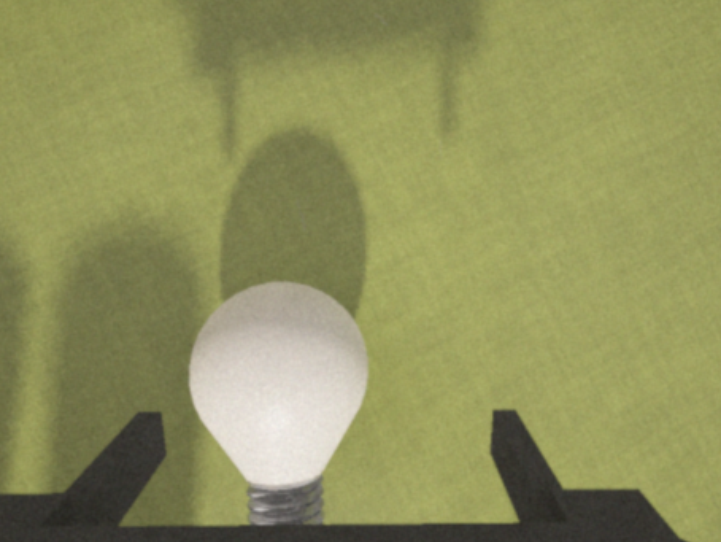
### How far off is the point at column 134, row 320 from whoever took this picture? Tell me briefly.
18.4 cm, roughly.

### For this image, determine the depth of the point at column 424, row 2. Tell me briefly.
Maybe 20.8 cm.

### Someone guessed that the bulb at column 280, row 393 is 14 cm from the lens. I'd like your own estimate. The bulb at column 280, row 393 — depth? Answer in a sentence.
It's about 12.9 cm away.

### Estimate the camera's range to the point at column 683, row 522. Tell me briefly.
Depth: 19.2 cm.

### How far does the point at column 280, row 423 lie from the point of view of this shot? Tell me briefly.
13 cm or so.

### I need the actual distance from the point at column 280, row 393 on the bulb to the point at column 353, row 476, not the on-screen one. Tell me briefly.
Roughly 7.6 cm in a straight line.

